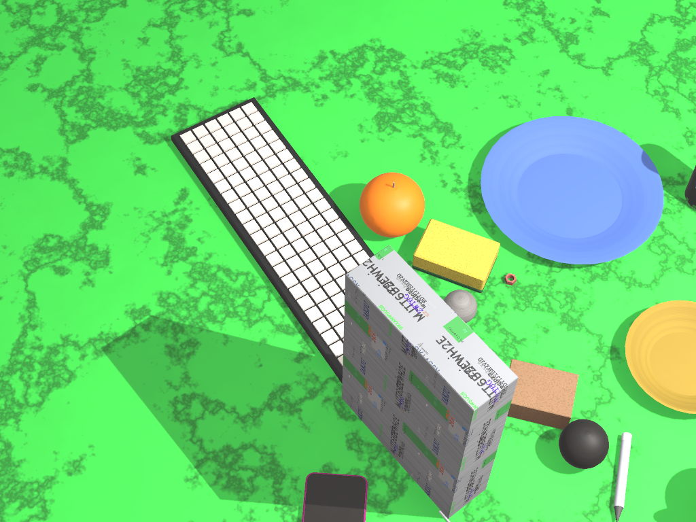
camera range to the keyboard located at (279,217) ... 1.59 m
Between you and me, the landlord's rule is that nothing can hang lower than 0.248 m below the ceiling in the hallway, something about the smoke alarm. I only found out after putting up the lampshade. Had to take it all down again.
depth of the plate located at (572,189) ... 1.638 m
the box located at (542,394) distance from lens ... 1.439 m
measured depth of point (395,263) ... 1.242 m
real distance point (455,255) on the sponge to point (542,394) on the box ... 0.214 m
